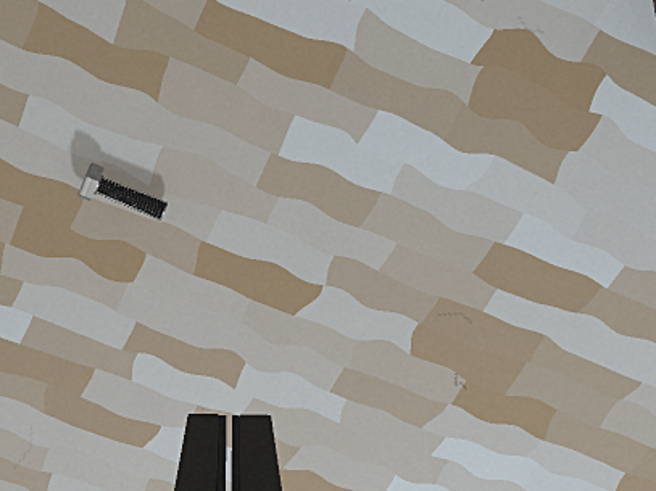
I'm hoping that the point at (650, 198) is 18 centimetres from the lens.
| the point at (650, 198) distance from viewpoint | 23.4 centimetres |
